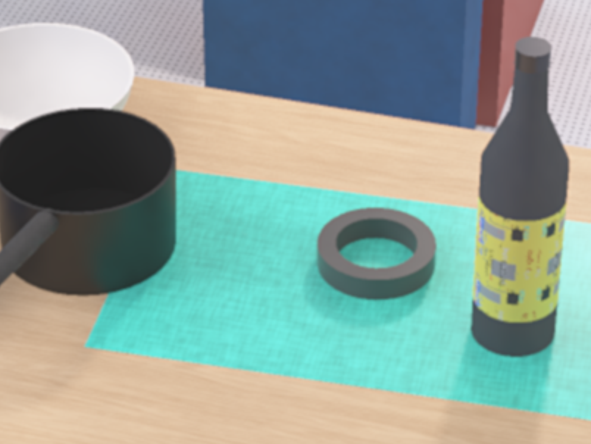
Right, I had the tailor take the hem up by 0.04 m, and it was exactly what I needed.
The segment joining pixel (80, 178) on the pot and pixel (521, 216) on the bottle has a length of 0.49 m.
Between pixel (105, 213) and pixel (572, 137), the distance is 1.97 m.
